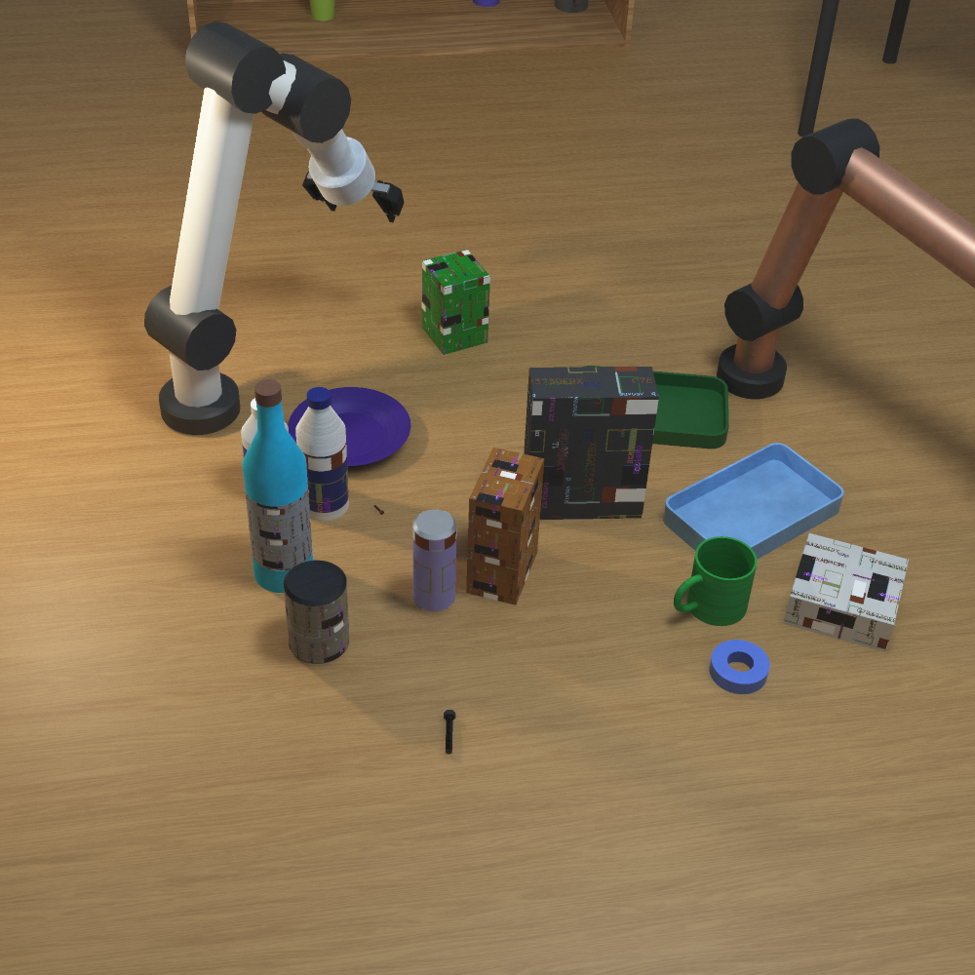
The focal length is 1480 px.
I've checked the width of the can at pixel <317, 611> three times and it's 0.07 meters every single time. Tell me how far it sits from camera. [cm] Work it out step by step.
Physical size ~ 7.0 cm (from the question)
Endpoints: (286, 613), (347, 610)
Apparent size = sqrt((347 - 286)**2 + (613 - 610)**2) = 61 px
Distance from the camera = focal length * physical size / apparent size = 1480 * 7.0 / 61 = 169.8 cm
